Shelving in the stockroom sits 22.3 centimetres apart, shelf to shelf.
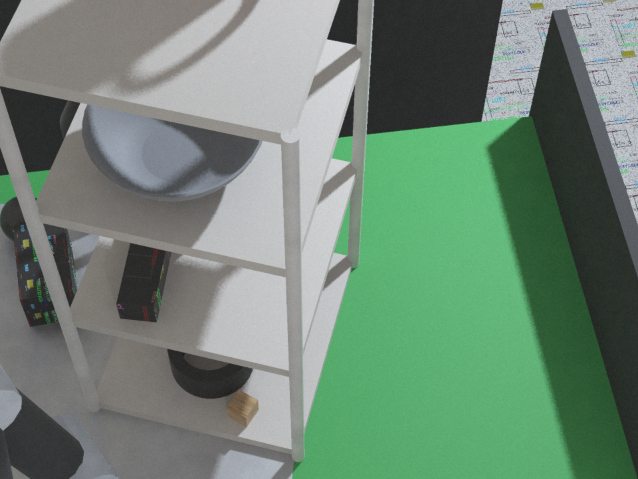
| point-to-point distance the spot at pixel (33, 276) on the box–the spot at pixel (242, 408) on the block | 32.7 centimetres |
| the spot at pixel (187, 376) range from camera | 161.1 centimetres |
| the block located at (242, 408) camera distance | 161 centimetres |
